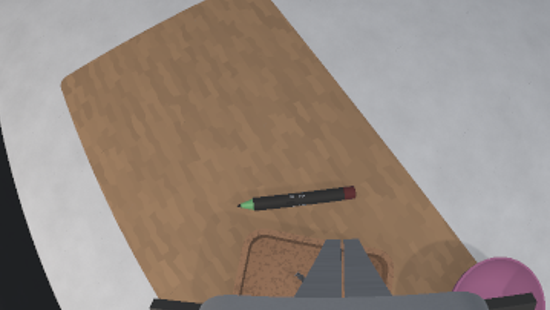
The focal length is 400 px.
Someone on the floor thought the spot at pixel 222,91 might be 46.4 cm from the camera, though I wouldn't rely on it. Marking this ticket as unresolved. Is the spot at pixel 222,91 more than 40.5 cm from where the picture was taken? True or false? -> true
